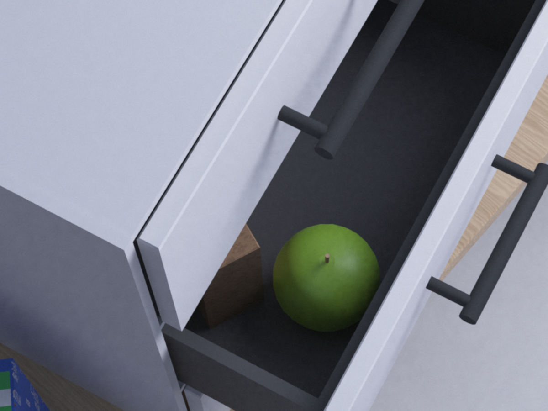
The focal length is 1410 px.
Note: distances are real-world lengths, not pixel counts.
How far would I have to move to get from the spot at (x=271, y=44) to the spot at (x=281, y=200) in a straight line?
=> 26.2 cm.
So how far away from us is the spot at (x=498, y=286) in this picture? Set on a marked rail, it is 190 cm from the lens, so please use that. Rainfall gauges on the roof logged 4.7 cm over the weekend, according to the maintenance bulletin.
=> 190 cm.
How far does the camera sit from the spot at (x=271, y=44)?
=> 66 cm.
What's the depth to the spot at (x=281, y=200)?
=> 91 cm.
